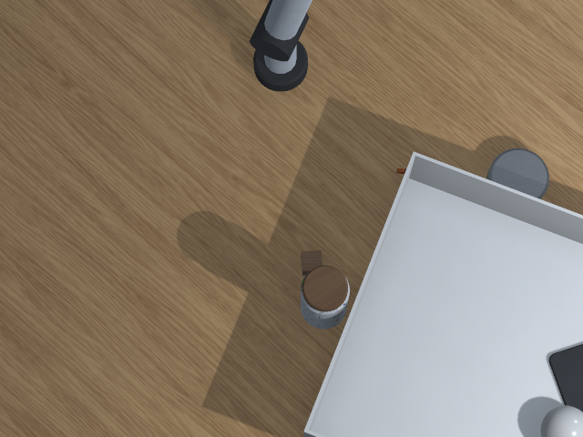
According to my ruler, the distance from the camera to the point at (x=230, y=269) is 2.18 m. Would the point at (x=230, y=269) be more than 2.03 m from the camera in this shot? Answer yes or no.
yes
